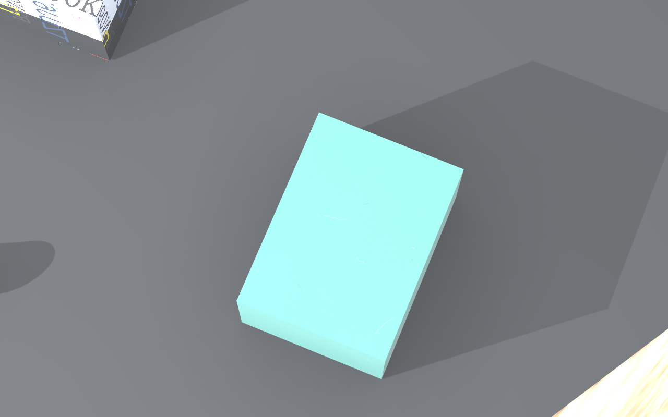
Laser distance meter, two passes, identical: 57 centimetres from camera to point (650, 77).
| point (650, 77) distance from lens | 57 centimetres |
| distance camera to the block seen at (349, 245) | 52 centimetres |
